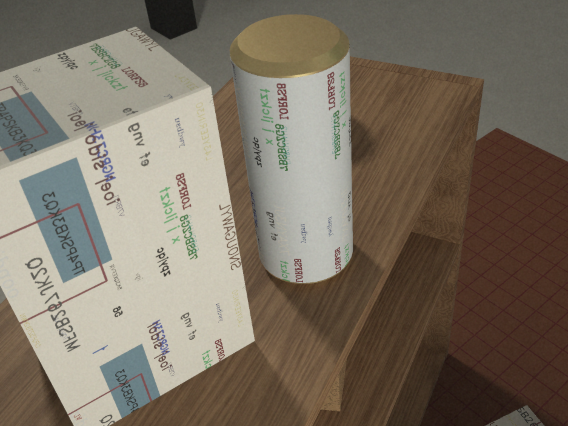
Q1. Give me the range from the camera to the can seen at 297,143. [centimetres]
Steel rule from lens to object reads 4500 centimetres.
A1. Roughly 30.2 centimetres. The 4500 centimetres figure must have the wrong number or unit.

